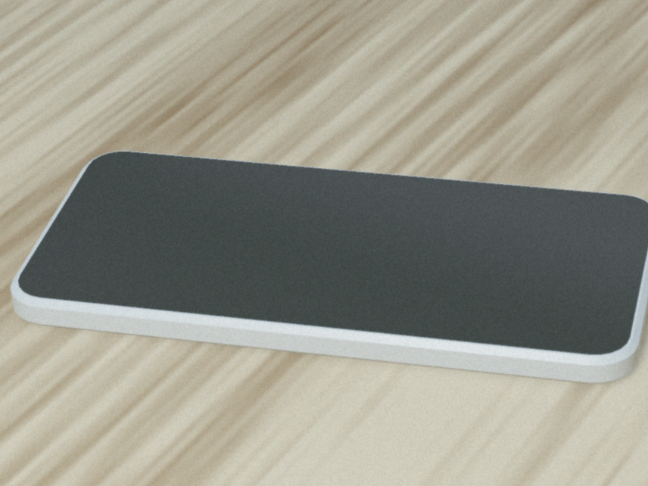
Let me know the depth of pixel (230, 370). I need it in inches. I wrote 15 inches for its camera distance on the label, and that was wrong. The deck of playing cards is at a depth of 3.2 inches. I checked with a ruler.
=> It's about 20.4 inches away.
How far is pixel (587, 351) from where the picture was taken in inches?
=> Pixel (587, 351) sits about 19.9 inches away.
